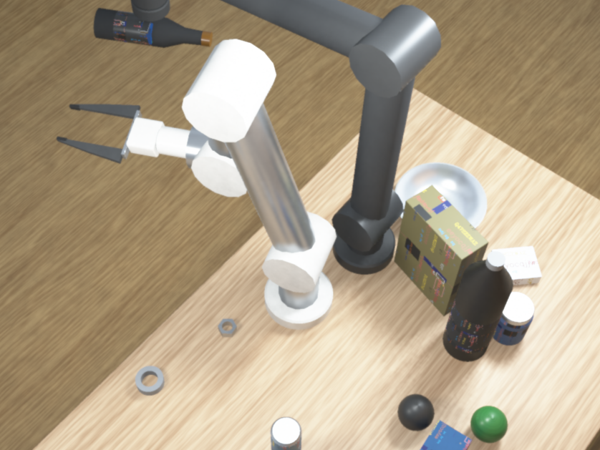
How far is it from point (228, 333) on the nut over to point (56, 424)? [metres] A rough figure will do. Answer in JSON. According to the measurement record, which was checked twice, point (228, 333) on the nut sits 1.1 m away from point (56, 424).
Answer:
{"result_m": 1.1}
